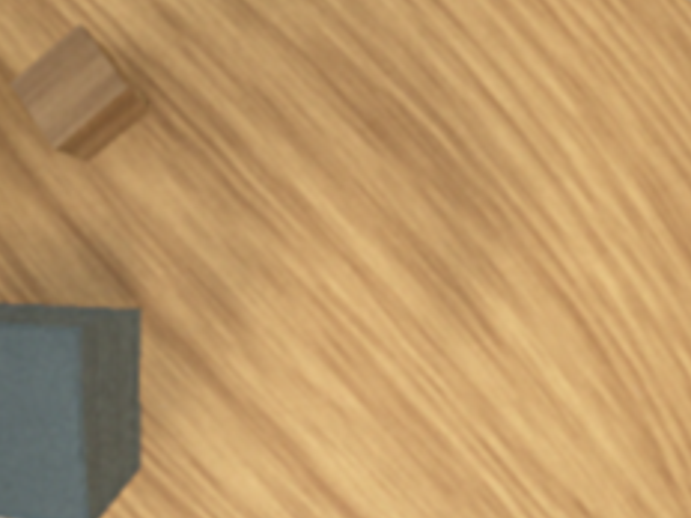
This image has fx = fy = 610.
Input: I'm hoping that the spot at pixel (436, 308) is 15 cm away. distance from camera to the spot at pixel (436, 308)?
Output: 17.1 cm
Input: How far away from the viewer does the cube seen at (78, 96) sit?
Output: 14.2 cm
